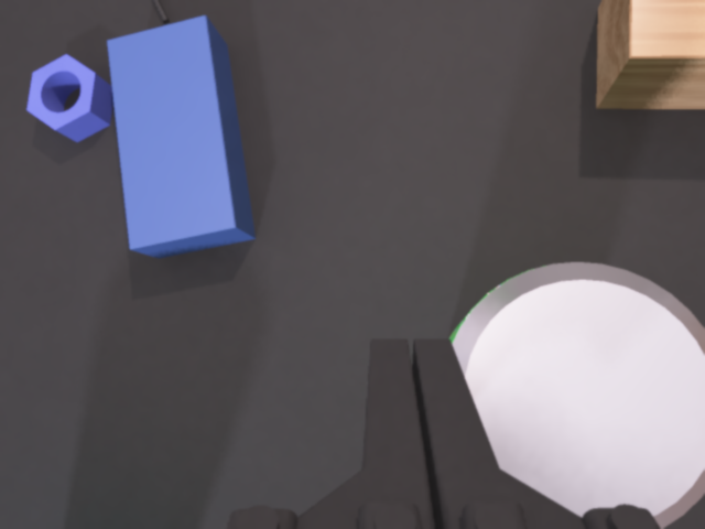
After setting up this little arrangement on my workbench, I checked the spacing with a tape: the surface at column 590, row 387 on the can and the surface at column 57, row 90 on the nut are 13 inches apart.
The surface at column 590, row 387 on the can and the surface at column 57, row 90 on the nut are 13 inches apart.
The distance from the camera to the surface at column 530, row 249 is 11 inches.
